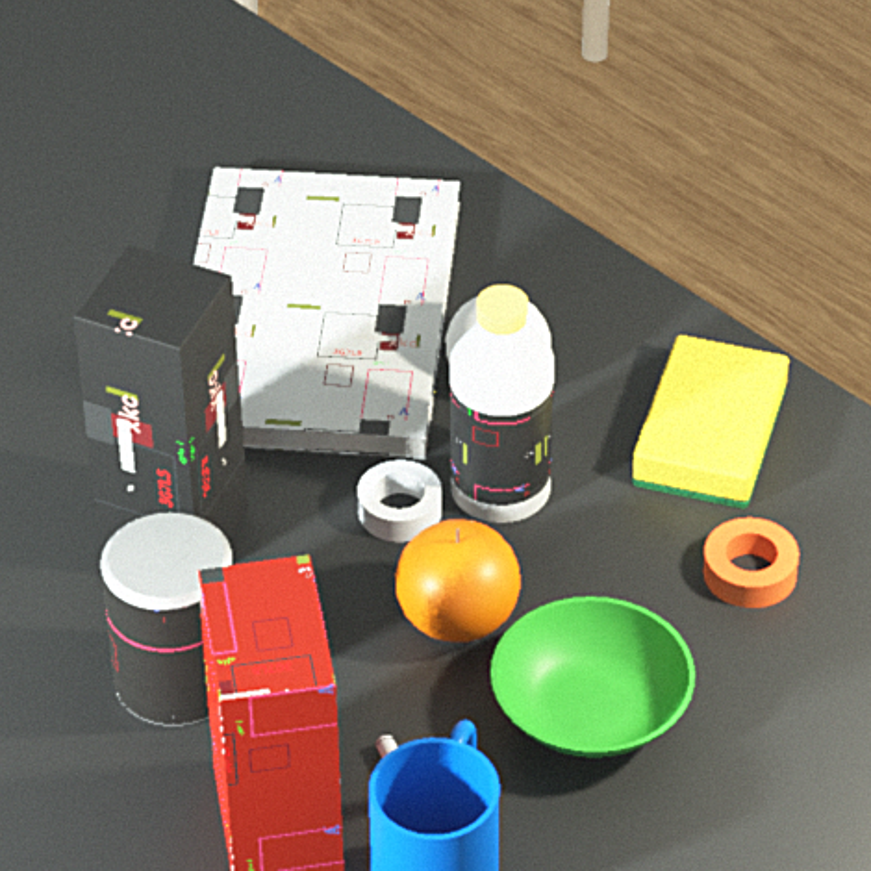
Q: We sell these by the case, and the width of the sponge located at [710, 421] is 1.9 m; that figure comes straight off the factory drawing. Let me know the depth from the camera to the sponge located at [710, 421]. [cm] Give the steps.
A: 1.9 m can't be right, so I'll go by the picture.
True size ≈ 7.7 cm
Edge pixels: (652, 403), (767, 439)
Size in pixels = √((767 - 652)² + (439 - 403)²) = 121 px
Focal length ≈ 3370 px
Depth = focal length · true size / size in pixels = 3370 · 7.7 / 121 = 214.5 cm
